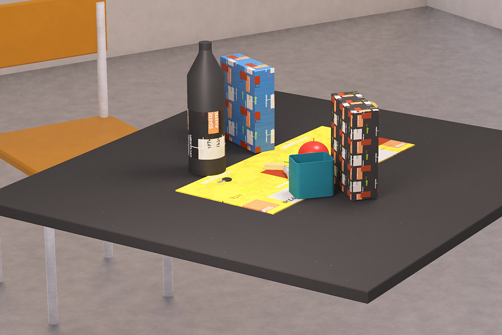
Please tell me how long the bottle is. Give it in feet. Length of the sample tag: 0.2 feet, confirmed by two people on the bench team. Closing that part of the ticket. 1
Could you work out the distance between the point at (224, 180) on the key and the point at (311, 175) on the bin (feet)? 0.8
